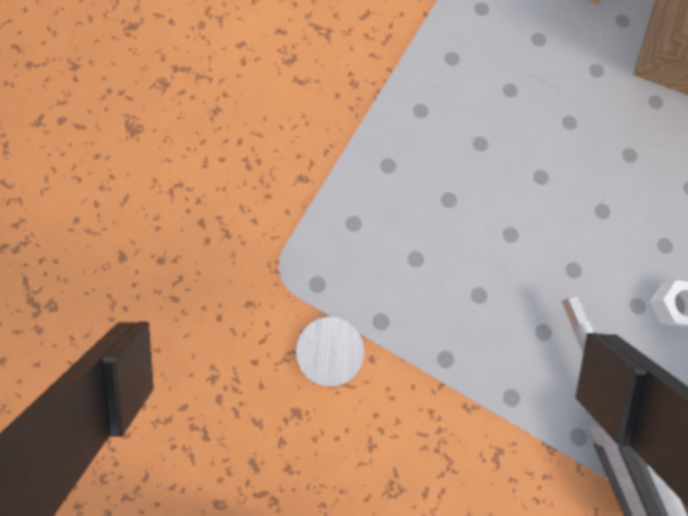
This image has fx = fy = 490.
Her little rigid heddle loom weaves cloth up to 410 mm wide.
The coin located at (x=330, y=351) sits 183 mm from the camera.
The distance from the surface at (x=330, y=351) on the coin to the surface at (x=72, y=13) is 178 mm.
